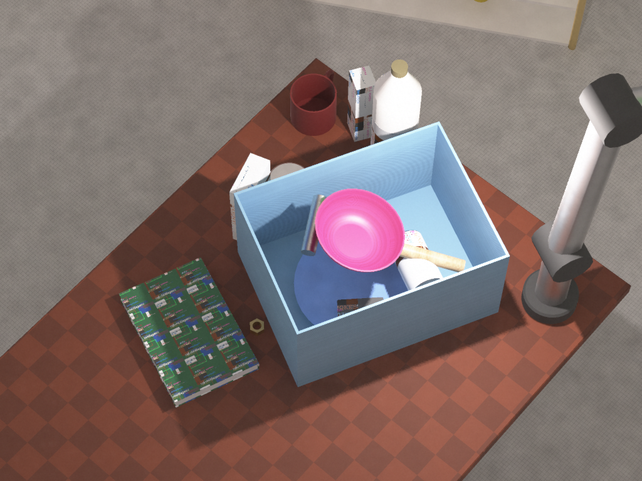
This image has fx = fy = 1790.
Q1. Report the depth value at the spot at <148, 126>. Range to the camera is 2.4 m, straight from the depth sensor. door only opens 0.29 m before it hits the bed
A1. 2.4 m

